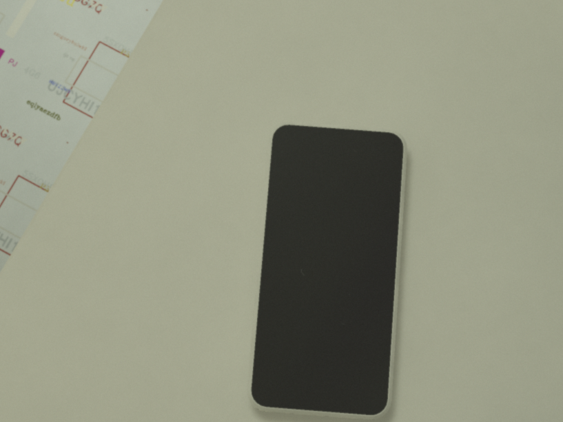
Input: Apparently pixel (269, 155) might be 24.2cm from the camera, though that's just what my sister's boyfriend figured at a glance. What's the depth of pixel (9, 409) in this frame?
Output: 59.6cm
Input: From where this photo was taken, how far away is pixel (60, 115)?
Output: 131.4cm
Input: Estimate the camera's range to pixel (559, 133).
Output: 61.9cm
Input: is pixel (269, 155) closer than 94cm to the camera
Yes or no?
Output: yes
